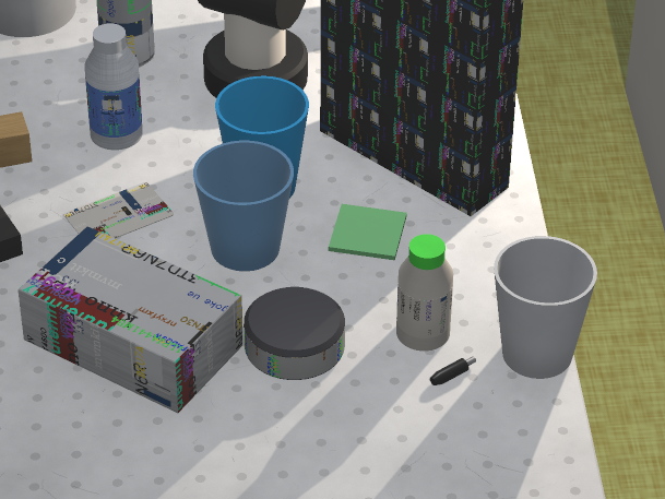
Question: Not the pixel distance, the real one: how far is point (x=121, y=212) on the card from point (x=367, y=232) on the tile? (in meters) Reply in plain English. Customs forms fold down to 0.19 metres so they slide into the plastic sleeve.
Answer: Between point (x=121, y=212) on the card and point (x=367, y=232) on the tile, the distance is 0.22 metres.

